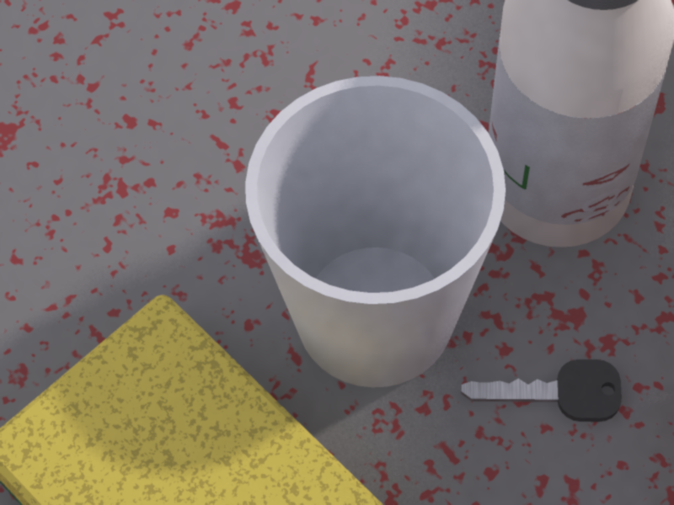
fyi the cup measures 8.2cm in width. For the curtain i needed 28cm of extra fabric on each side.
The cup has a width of 8.2cm.
